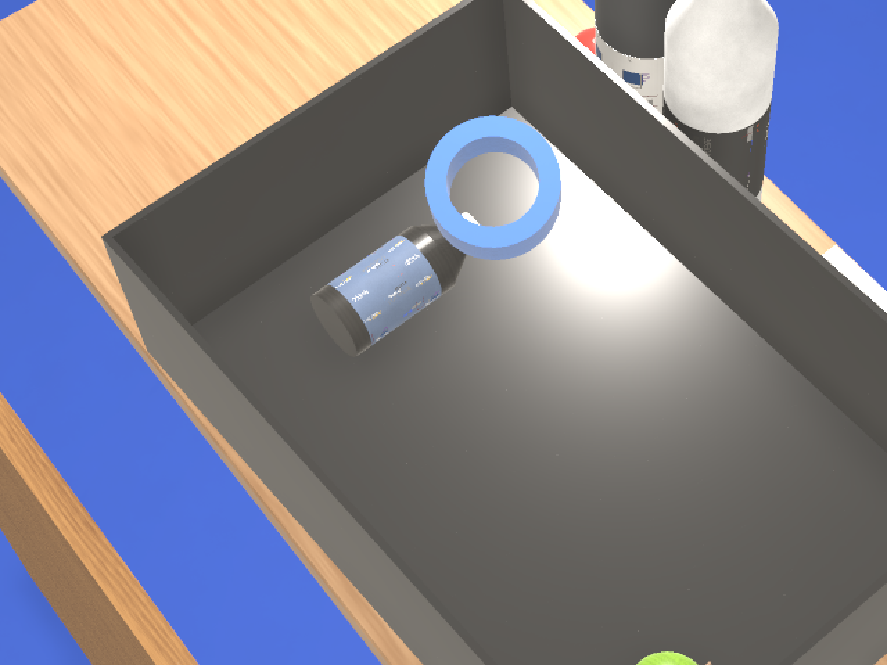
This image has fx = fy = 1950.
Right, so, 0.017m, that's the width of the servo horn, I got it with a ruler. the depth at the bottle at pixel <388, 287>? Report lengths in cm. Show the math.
Real size ~ 6.0 cm
Edges: (369, 255), (412, 315)
Size in the image = sqrt((412 - 369)**2 + (315 - 255)**2) = 74 px
Depth = focal length * real size / size in the image = 1950 * 6.0 / 74 = 158.1 cm
